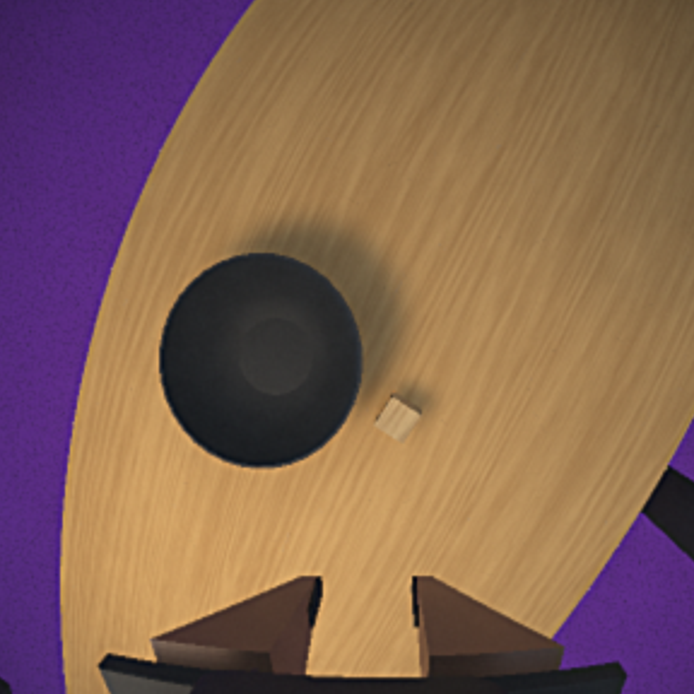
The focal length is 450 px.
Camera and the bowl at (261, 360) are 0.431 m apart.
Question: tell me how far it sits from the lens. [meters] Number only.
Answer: 0.431

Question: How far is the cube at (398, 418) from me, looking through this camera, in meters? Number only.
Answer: 0.39

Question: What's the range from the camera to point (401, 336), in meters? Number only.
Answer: 0.416

